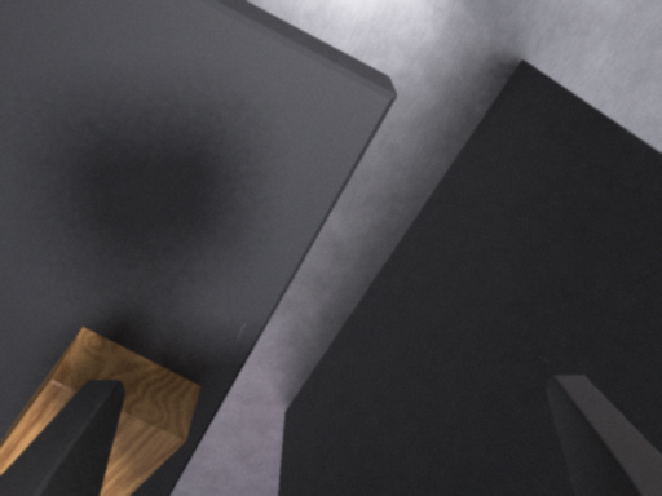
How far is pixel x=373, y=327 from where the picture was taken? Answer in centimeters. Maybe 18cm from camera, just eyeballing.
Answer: 101.5cm
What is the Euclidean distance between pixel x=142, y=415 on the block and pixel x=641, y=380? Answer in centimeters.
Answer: 40.8cm
